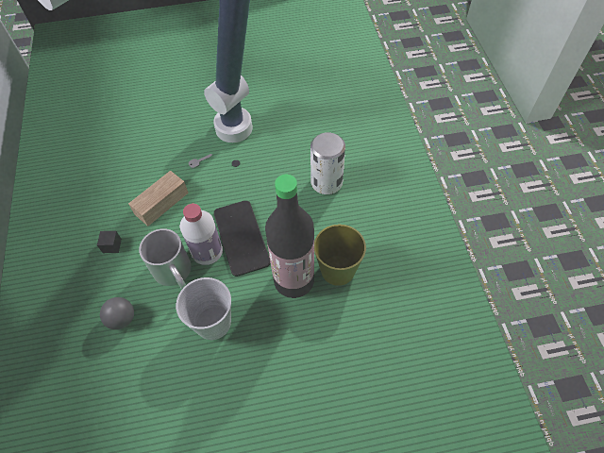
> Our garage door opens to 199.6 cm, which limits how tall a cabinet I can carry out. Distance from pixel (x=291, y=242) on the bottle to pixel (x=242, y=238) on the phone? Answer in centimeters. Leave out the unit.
24.6
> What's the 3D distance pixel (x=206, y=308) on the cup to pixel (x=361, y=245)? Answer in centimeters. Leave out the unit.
30
